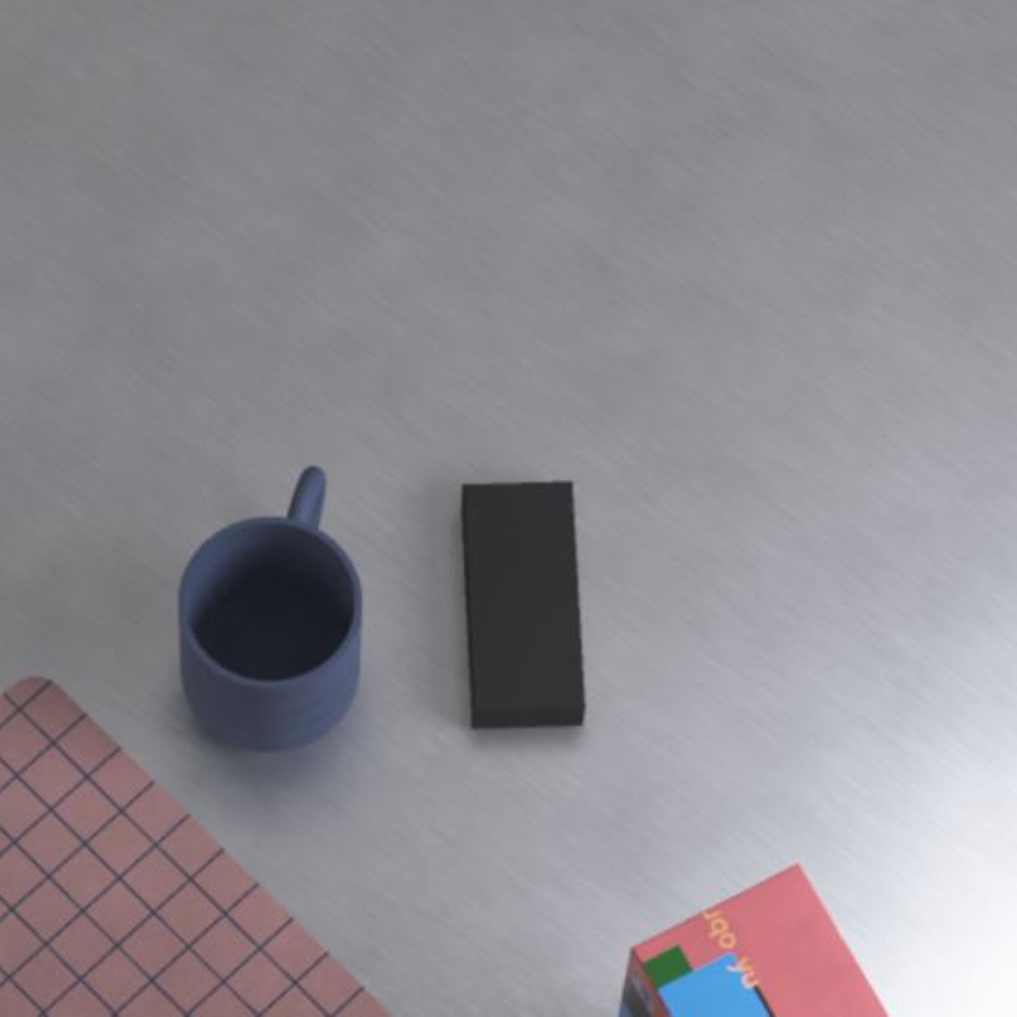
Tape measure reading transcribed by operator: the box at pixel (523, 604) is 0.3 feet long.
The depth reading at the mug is 6.8 feet.
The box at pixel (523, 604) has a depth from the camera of 6.8 feet.
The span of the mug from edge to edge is 0.2 feet.
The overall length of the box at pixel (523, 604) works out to 0.3 feet.
